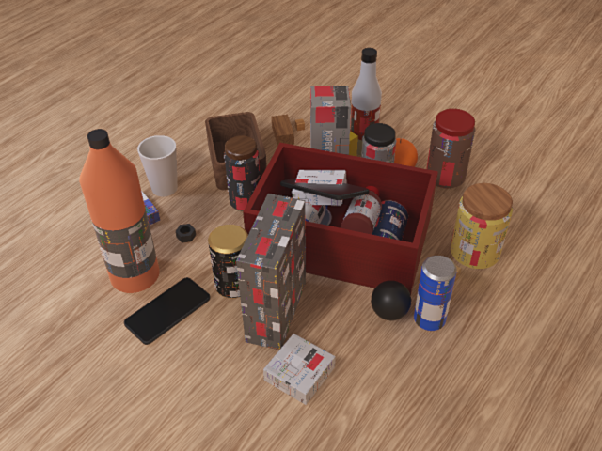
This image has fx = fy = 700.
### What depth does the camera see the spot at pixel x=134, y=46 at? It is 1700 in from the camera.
That 1700 in doesn't fit this picture. I'd estimate 71.3 in.

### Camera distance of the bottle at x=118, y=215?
Close to 43.1 in.

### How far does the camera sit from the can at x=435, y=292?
42.7 in.

